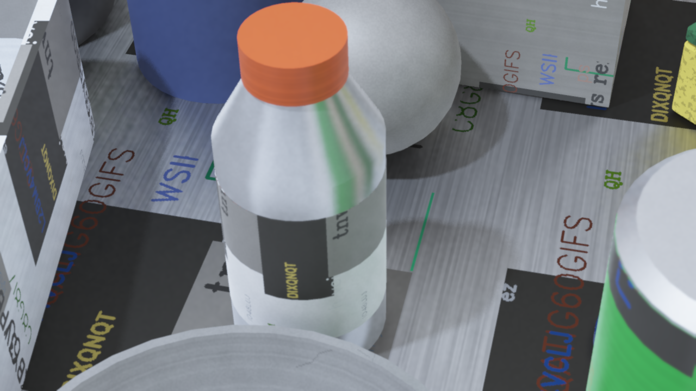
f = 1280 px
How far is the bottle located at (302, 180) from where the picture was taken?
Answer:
35cm
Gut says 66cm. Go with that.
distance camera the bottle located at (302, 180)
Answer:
35cm
